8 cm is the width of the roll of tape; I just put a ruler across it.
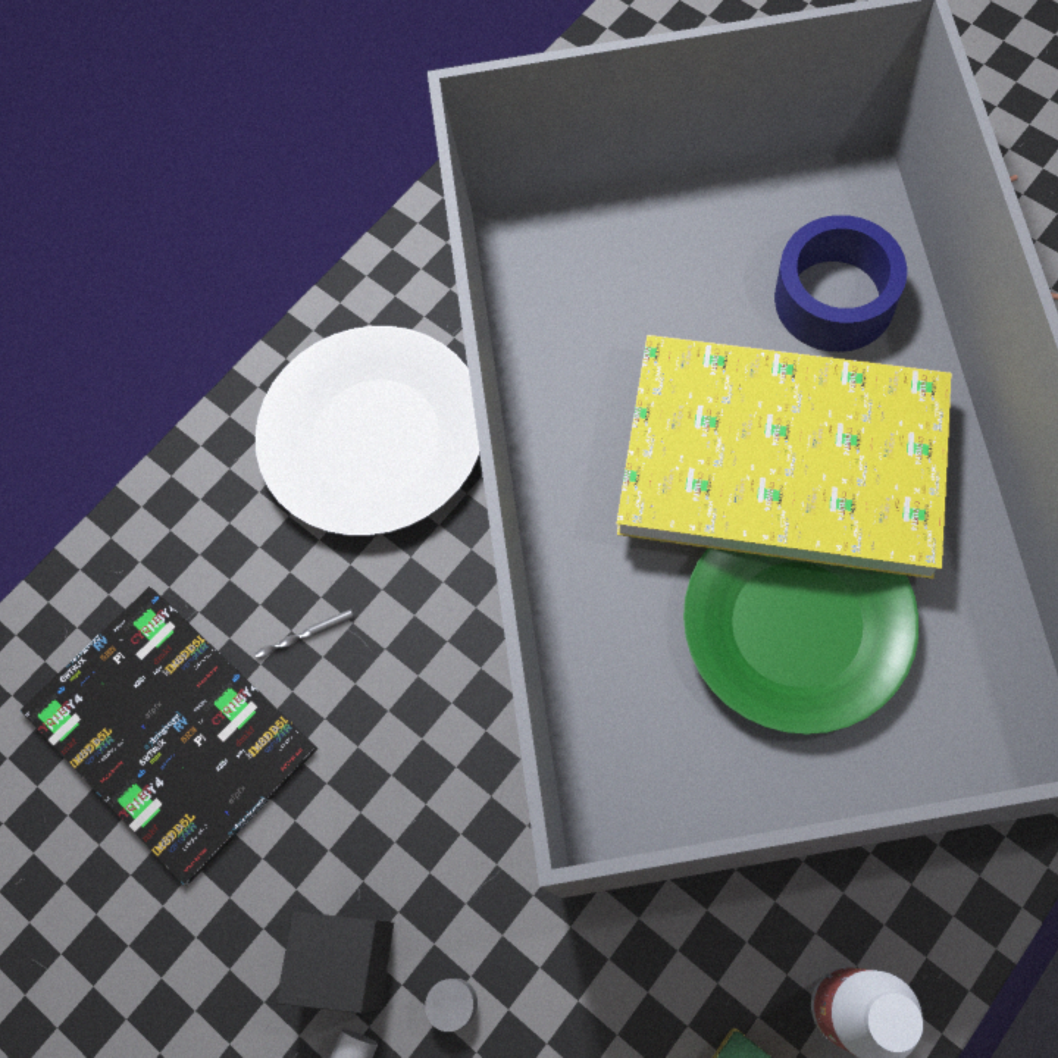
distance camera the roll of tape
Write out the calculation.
Real size = 8.0 cm (given)
Edge pixels: (780, 263), (897, 302)
Size in the image = √((897 - 780)² + (302 - 263)²) = 123 px
Focal length ≈ 1120 px
Depth = focal length × real size / size in the image = 1120 × 8.0 / 123 = 72.8 cm
